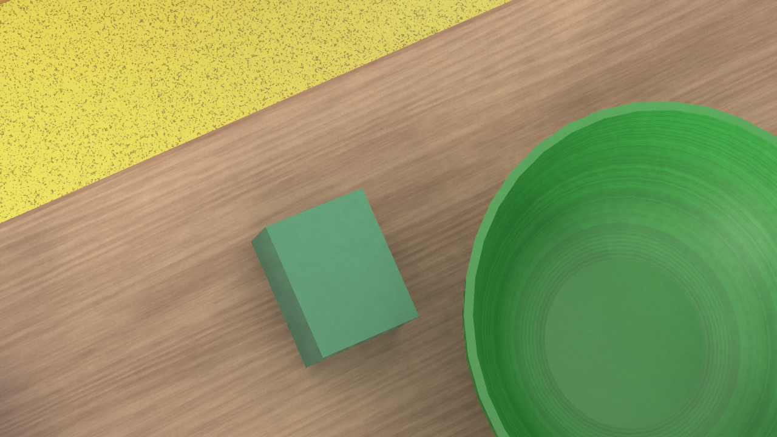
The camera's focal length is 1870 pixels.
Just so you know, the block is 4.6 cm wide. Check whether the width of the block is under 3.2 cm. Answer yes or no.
no
